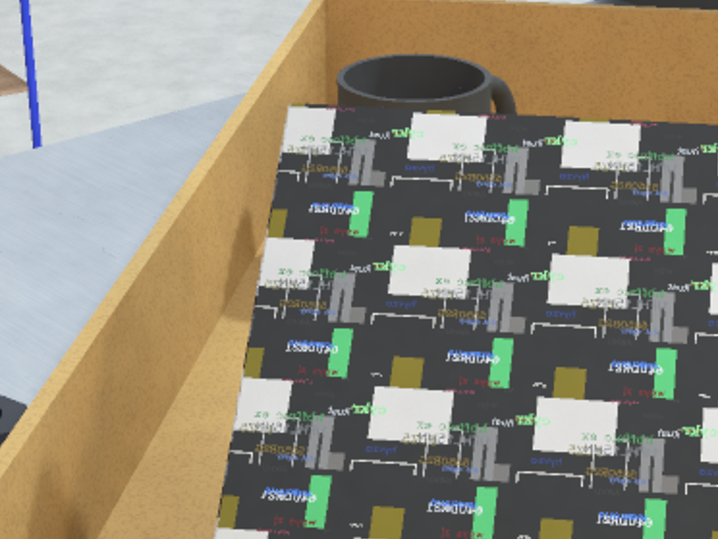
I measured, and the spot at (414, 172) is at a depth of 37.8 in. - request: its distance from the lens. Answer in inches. 37.8 in
